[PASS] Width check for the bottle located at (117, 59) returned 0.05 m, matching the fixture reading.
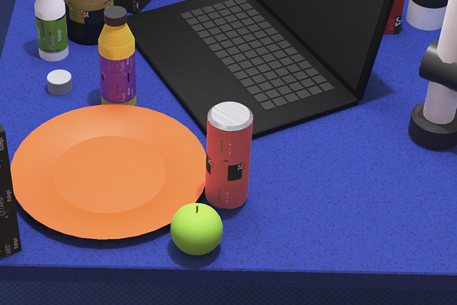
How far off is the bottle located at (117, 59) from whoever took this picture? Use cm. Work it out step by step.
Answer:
Physical span = 5.0 cm (given)
Edges: (99, 56), (135, 55)
Apparent span = sqrt((135 - 99)^2 + (56 - 55)^2) = 36 px
Focal length: about 970 px
Distance from the camera = focal length * physical span / apparent span = 970 * 5.0 / 36 = 134.7 cm
